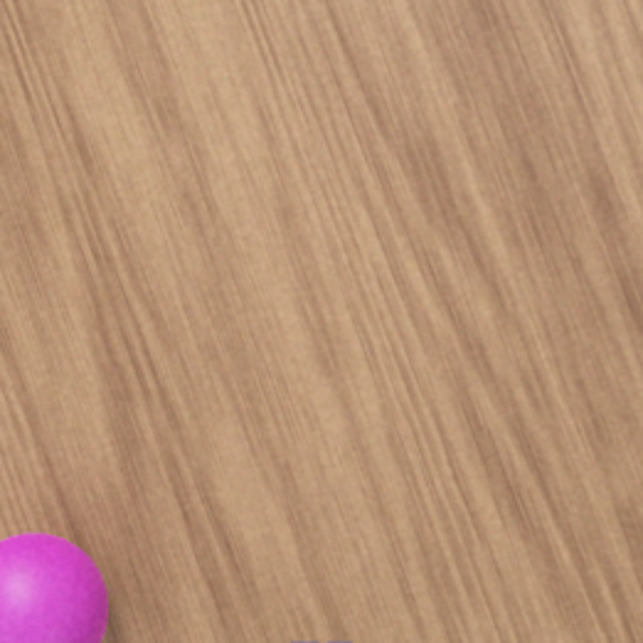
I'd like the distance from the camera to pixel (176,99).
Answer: 0.183 m
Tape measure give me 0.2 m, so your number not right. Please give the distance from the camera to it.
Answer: 0.2 m
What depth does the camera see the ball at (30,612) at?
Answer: 0.18 m
